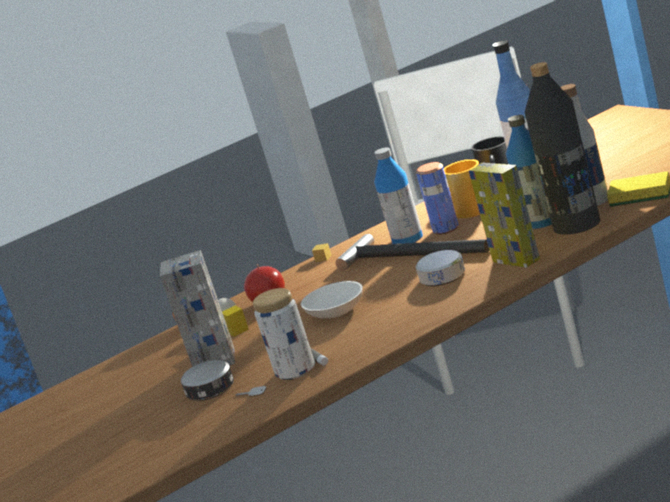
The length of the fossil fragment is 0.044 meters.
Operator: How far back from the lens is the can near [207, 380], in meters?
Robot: It's roughly 2.3 meters from the lens.
